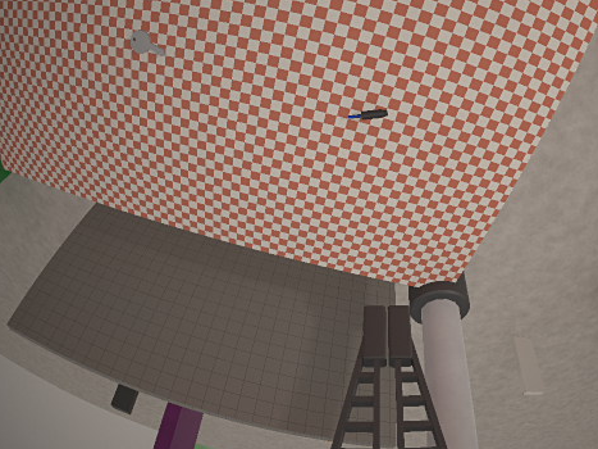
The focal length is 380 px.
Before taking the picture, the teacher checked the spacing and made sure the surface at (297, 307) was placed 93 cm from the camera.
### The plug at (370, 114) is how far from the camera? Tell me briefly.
It's 41.5 cm away.

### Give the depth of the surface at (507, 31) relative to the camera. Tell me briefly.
32.3 cm from the camera.

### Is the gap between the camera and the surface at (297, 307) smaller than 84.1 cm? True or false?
False.

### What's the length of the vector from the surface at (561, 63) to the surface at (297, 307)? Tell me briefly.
I get 77.7 cm.

